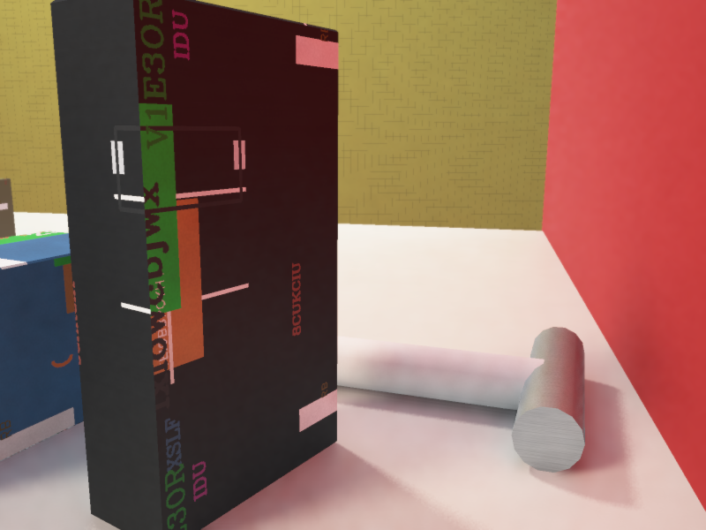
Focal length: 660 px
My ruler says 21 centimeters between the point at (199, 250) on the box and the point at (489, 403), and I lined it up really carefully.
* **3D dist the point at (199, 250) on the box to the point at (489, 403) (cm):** 21
